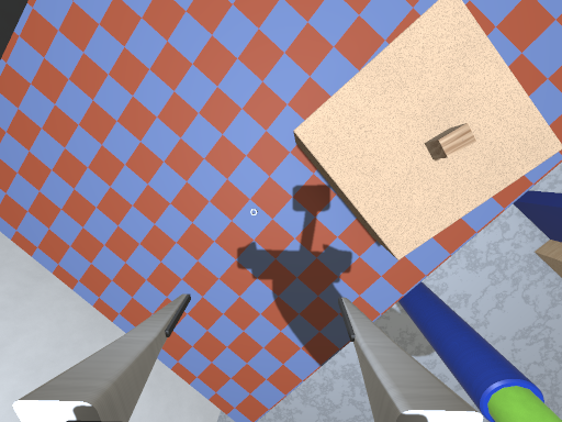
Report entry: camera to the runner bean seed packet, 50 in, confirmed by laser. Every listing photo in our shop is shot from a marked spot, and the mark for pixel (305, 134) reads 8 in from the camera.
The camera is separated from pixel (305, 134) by 8 in.
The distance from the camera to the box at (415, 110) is 8 in.
